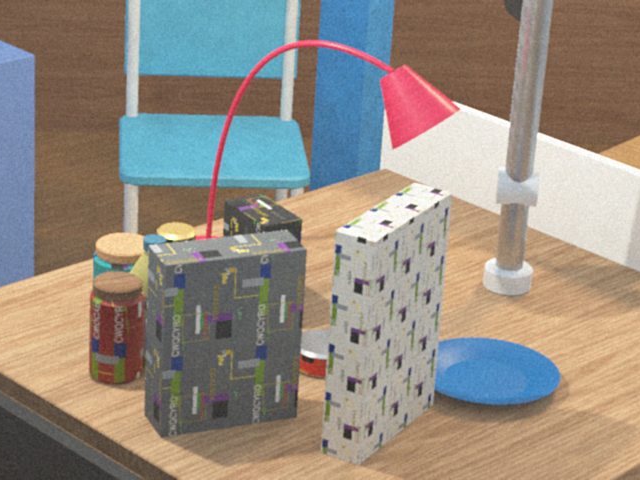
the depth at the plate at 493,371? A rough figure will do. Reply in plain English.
The distance between the lens and the plate at 493,371 is 9 ft.

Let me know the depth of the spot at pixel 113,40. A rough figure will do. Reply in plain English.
The camera sees the spot at pixel 113,40 at a depth of 20 ft.

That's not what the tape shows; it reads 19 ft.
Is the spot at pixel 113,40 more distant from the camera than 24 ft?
no

